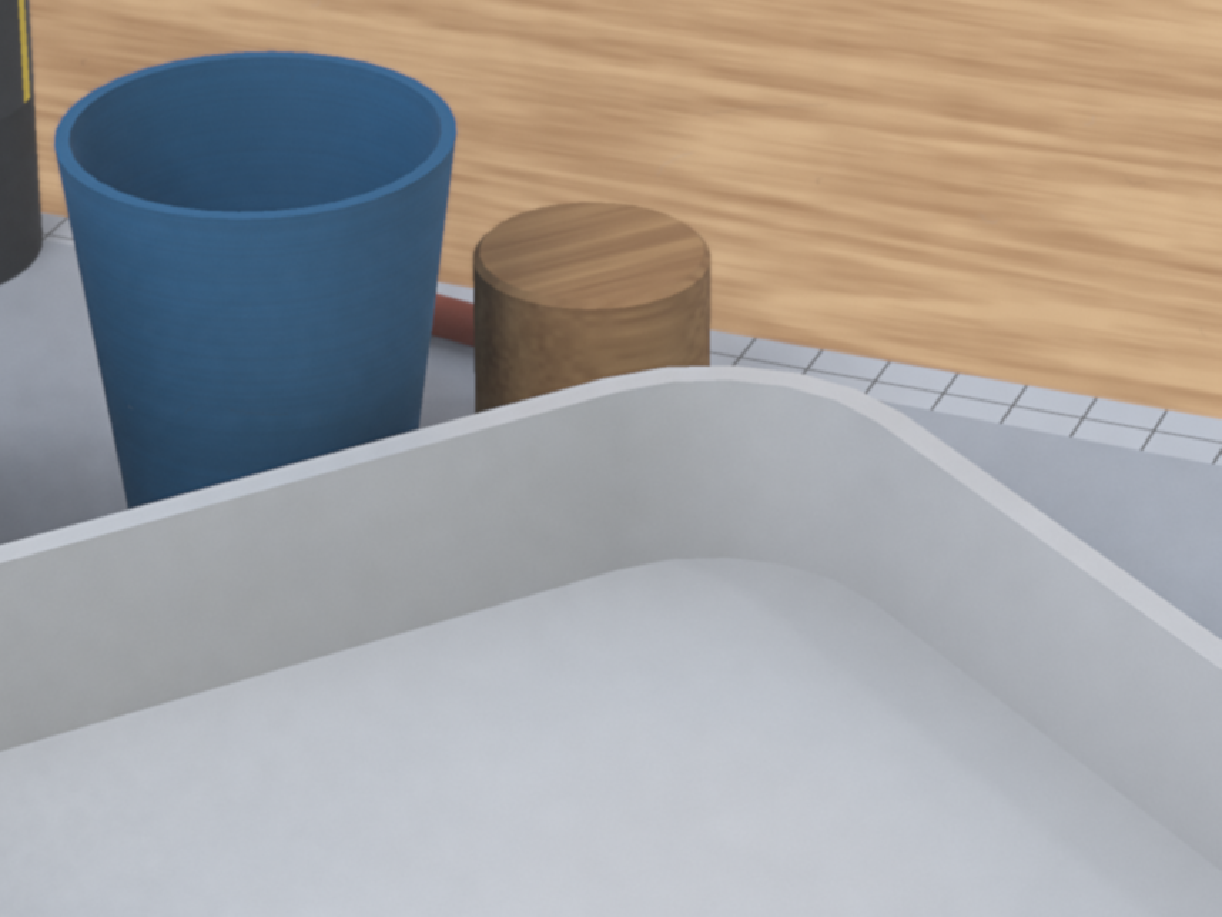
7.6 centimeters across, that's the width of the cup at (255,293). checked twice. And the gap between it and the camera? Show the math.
Real span = 7.6 cm (your figure)
Edge pixels: (86, 298), (444, 225)
Span in pixels = √((444 - 86)² + (298 - 225)²) = 365 px
Focal length ≈ 4950 px
Distance from the camera = focal length · real span / span in pixels = 4950 · 7.6 / 365 = 103.1 cm
